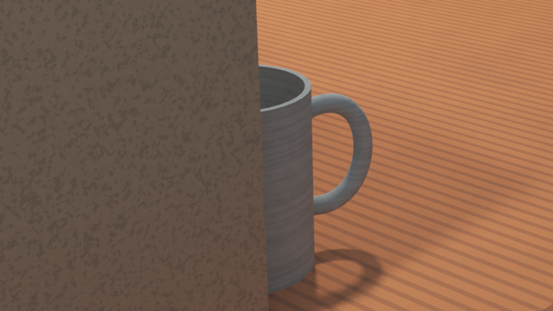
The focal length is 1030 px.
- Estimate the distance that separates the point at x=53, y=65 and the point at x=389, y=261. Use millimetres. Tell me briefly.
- Straight-line distance, the point at x=53, y=65 to the point at x=389, y=261: 236mm.
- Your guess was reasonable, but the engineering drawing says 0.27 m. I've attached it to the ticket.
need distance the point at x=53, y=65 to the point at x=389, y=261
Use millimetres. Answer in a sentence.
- The segment joining the point at x=53, y=65 and the point at x=389, y=261 has a length of 270mm.
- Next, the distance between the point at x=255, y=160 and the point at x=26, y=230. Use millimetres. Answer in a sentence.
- In the real scene, the point at x=255, y=160 and the point at x=26, y=230 are separated by 115mm, point to point.
